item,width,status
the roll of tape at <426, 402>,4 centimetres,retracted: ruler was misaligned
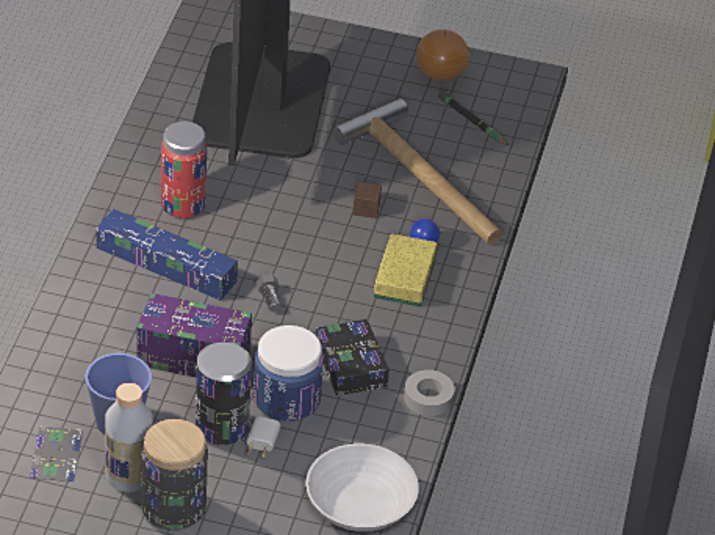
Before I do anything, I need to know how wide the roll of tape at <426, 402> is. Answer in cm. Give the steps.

Depth ~ 355.7 cm
Edges: (406, 392), (452, 392)
Size in pixels = 452 - 406 = 46 px
Focal length ~ 2850 px
Physical size = depth * size in pixels / focal length = 355.7 * 46 / 2850 = 5.7 cm
